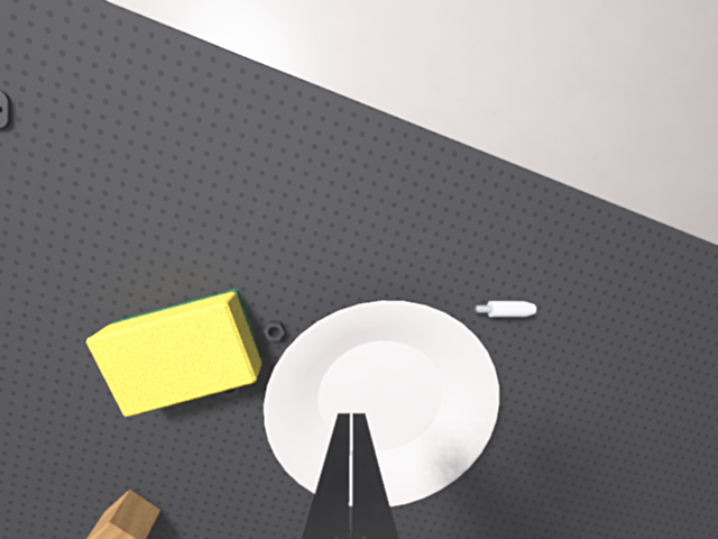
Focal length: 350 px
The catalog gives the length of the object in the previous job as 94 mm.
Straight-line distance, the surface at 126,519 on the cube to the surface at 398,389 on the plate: 226 mm.
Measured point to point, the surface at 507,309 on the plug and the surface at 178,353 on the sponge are 227 mm apart.
